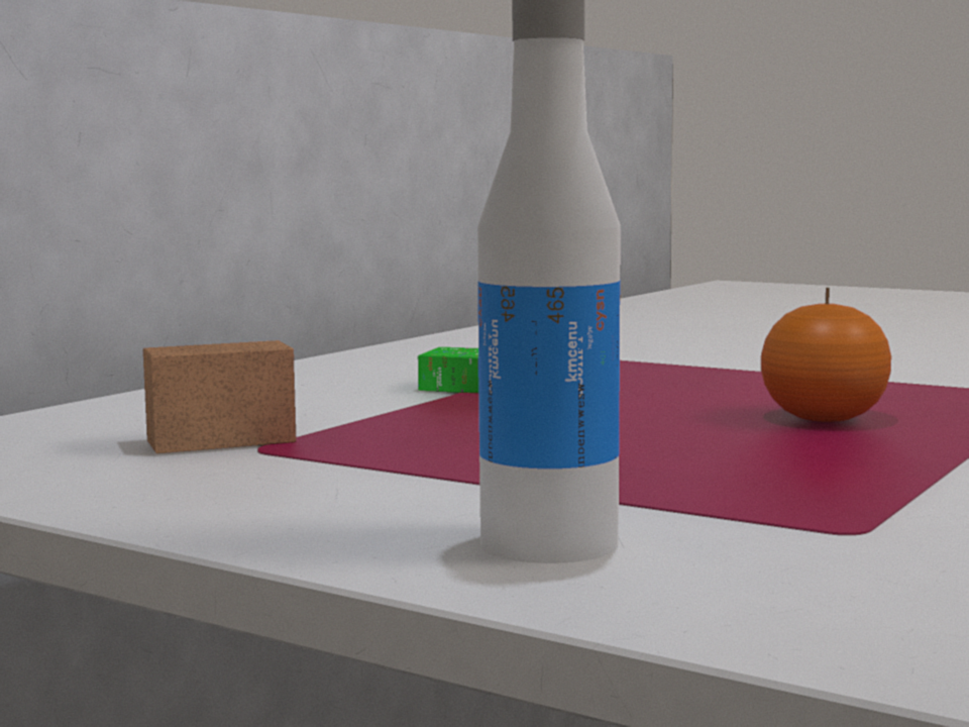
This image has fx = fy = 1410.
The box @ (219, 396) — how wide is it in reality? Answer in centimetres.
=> About 6 centimeters.
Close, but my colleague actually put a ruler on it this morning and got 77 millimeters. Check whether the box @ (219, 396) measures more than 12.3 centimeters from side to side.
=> No.
